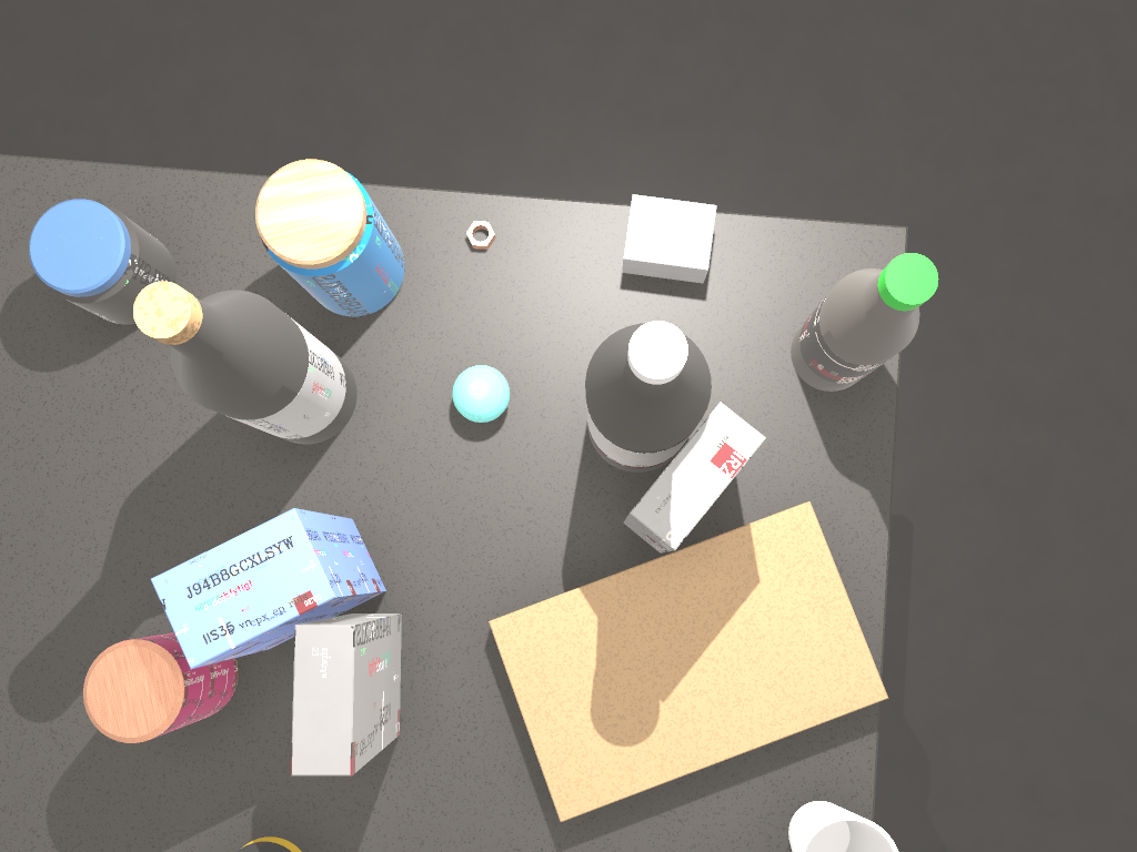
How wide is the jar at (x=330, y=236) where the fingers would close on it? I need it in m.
0.073 metres.
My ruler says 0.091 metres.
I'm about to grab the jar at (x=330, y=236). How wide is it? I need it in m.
0.091 metres.
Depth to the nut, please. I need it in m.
1.124 metres.
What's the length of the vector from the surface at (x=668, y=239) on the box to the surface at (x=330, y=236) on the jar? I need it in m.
0.316 metres.
